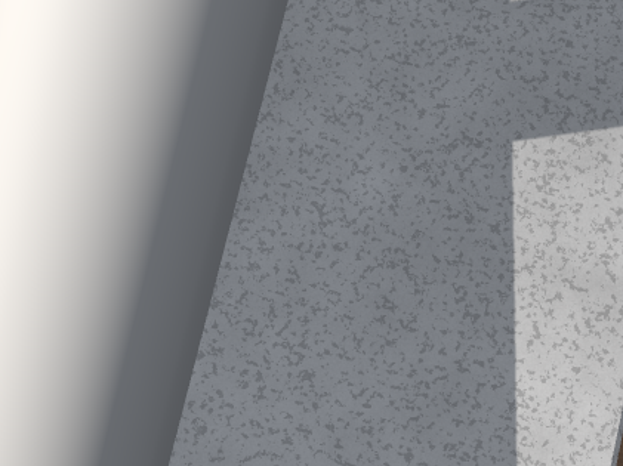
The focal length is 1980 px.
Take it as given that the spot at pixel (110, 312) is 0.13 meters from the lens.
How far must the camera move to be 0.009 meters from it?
0.121 meters
